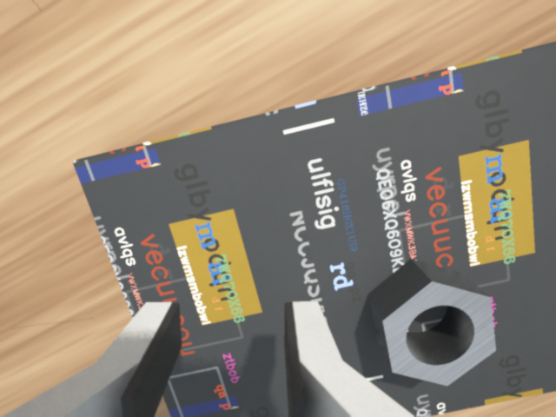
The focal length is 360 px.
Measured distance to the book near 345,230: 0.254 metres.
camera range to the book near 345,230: 0.254 metres
